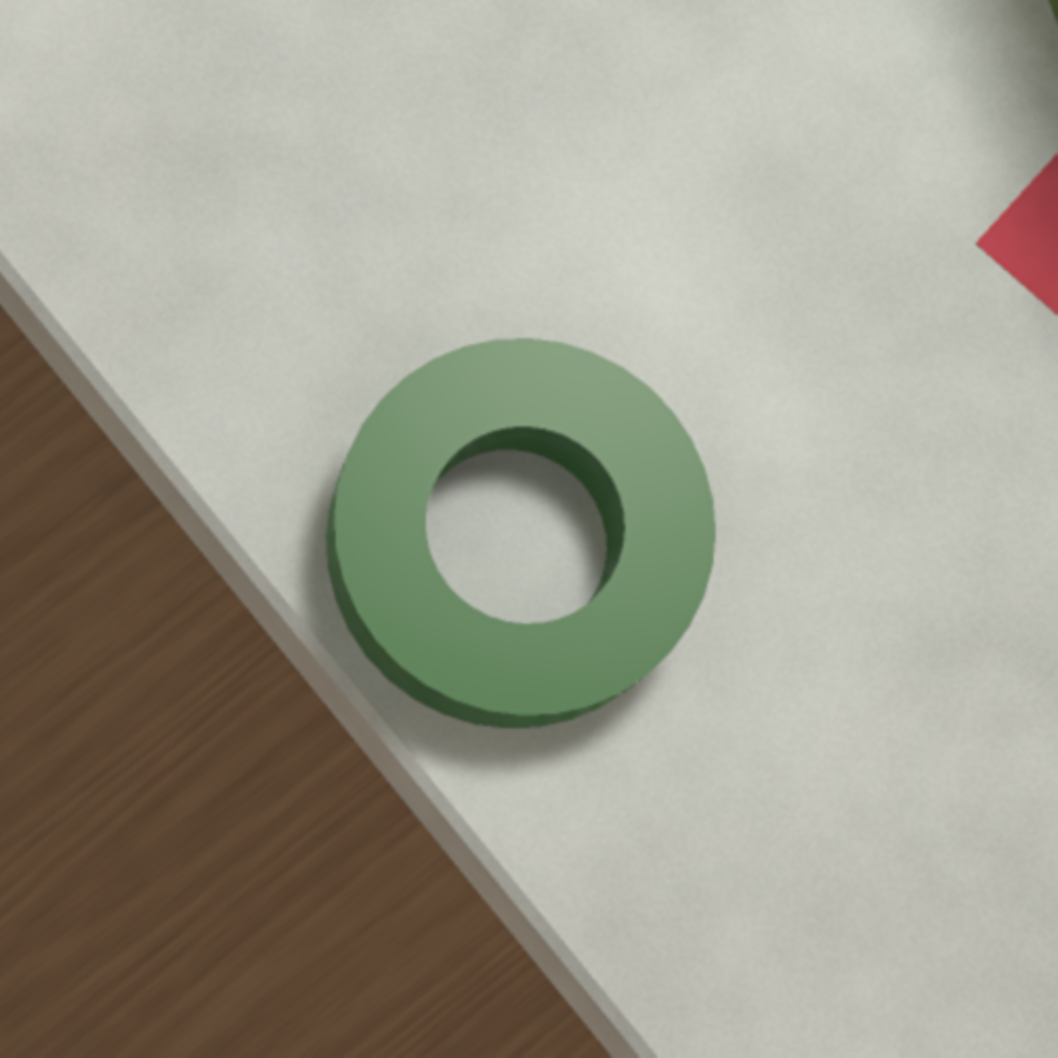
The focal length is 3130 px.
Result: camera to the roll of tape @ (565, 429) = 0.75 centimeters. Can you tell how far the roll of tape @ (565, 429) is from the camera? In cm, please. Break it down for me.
0.75 centimeters can't be right, so I'll go by the picture.
Physical size ≈ 6.1 cm
Edge pixels: (349, 449), (691, 620)
Size in pixels = √((691 - 349)² + (620 - 449)²) = 382 px
Depth = focal length · physical size / size in pixels = 3130 · 6.1 / 382 = 50.0 cm
